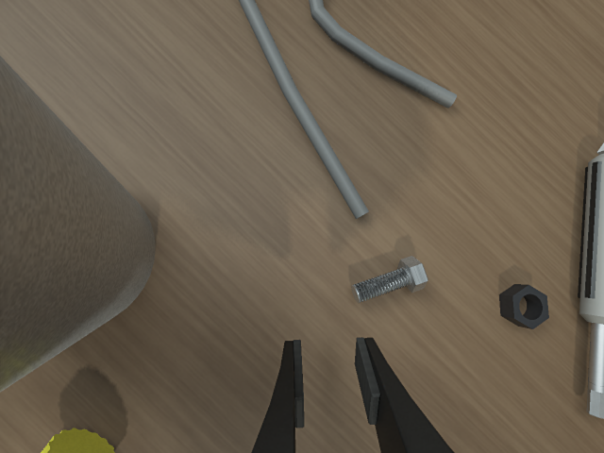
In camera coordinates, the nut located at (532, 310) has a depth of 14 centimeters.
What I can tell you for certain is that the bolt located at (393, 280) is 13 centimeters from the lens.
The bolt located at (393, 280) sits 13 centimeters from the camera.
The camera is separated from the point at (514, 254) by 15 centimeters.
